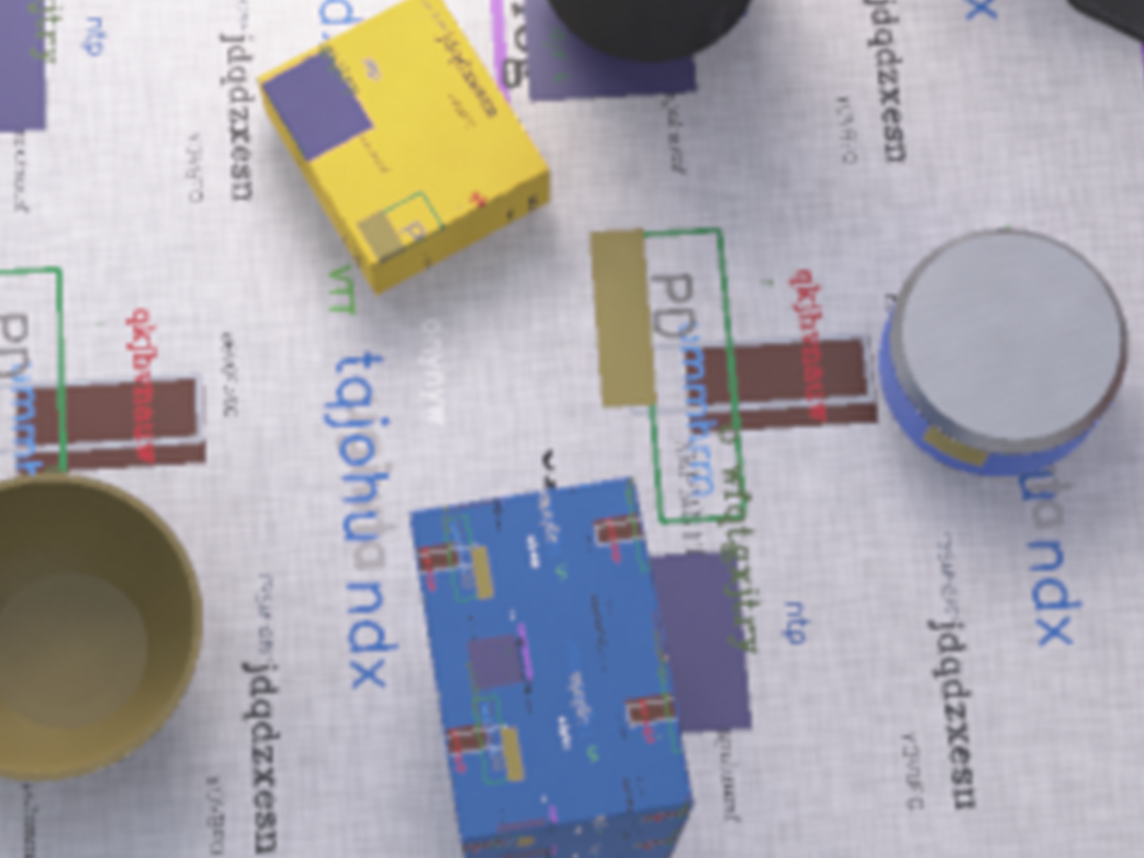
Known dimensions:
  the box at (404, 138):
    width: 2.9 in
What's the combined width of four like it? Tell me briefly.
It works out to 11.6 in.
